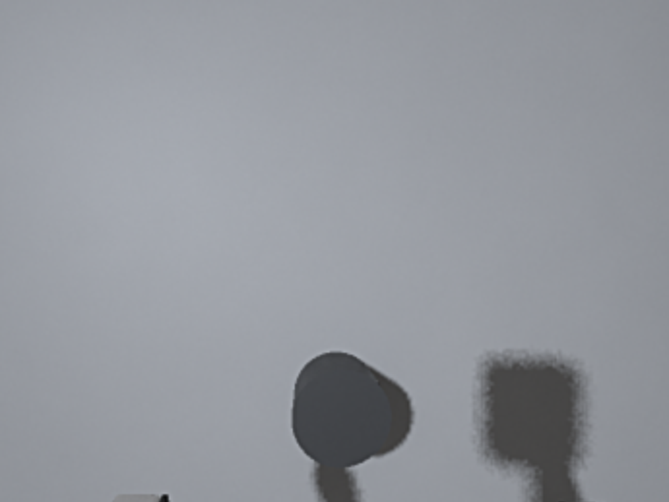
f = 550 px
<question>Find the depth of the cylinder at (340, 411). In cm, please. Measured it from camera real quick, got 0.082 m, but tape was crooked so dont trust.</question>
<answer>19.4 cm</answer>
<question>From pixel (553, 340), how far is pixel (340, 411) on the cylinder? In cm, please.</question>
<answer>11.2 cm</answer>
